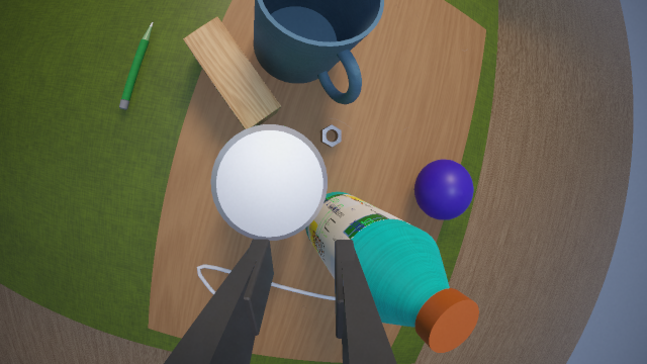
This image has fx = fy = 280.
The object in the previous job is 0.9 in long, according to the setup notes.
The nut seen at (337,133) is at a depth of 11 in.
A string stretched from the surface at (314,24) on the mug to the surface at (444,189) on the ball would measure 8.4 in.
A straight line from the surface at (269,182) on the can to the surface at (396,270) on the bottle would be 3.5 in long.
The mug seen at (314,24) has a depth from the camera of 10.4 in.
